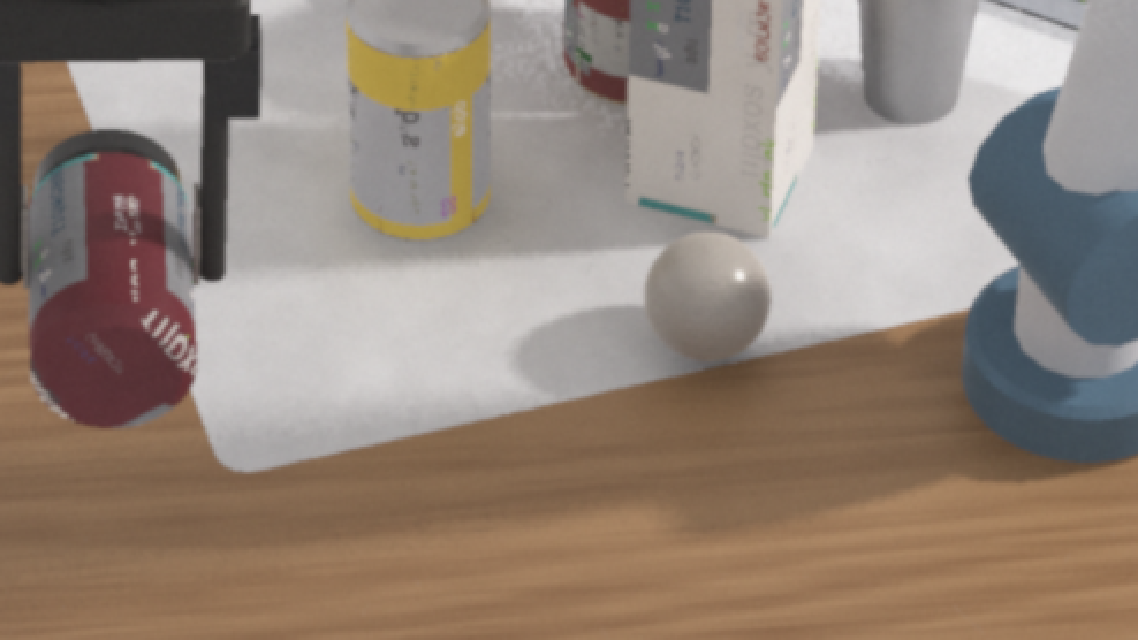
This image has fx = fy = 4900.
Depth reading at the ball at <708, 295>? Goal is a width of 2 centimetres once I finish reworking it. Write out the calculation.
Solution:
Actual size ≈ 5.7 cm
Edges: (643, 296), (770, 296)
Apparent size = 770 − 643 = 127 px
Distance = focal length × actual size ÷ apparent size = 4900 × 5.7 ÷ 127 = 219.9 cm
